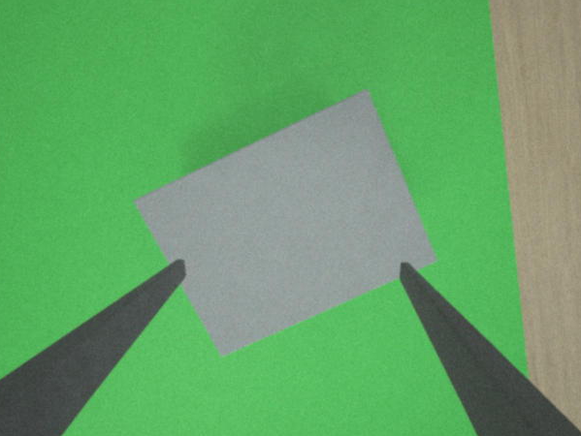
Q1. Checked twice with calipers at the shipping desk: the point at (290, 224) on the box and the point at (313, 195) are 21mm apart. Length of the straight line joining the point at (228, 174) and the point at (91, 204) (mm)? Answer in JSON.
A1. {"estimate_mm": 153}

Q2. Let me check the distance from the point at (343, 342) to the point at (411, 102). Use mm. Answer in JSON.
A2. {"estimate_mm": 208}

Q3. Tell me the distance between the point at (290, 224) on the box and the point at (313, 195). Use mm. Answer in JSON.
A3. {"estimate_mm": 21}

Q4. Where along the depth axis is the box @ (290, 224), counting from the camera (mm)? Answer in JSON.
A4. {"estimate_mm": 183}

